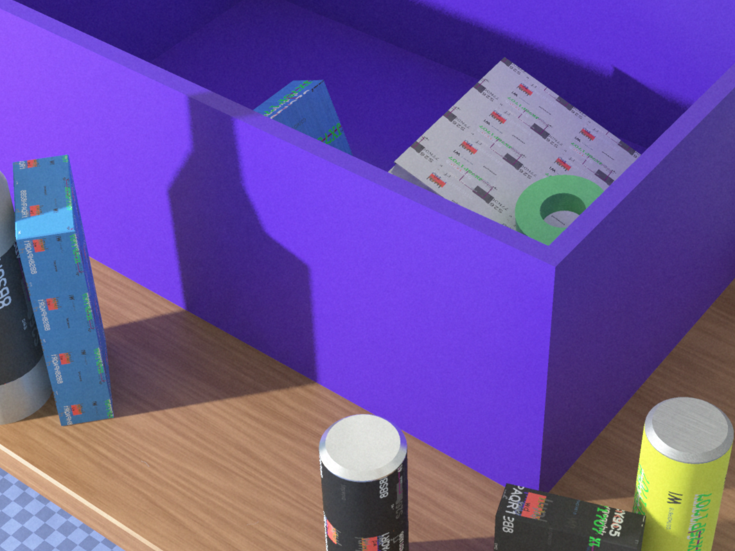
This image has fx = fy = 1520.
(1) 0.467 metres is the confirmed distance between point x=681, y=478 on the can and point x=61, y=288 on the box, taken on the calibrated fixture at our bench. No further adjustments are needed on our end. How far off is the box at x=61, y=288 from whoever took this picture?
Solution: about 1.126 metres
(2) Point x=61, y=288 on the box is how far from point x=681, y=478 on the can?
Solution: 0.467 metres
